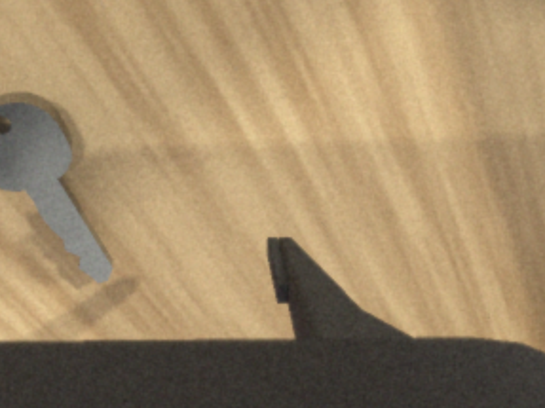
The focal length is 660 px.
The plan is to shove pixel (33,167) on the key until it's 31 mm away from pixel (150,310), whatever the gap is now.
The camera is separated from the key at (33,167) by 121 mm.
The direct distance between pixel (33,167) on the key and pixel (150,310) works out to 52 mm.
